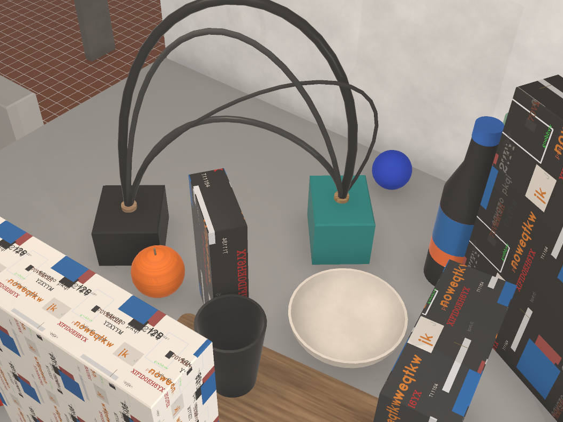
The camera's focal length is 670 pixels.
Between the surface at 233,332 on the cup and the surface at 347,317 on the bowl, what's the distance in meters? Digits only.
0.147
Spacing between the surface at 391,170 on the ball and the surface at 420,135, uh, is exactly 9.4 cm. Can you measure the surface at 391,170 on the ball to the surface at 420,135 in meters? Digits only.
0.094
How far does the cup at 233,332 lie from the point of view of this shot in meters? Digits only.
0.69
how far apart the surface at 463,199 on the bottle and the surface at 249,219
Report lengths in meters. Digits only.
0.292
